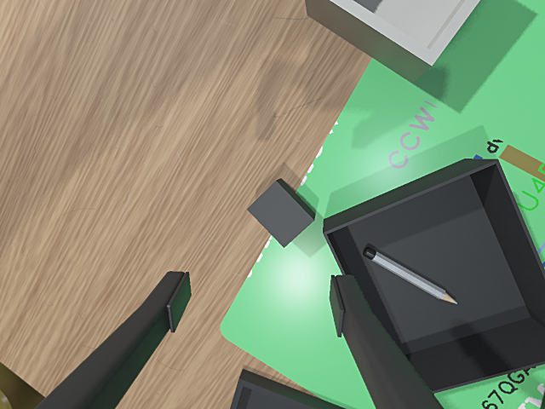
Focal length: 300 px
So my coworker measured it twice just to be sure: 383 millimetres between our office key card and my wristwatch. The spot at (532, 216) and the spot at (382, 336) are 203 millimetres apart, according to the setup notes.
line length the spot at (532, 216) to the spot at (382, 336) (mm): 203
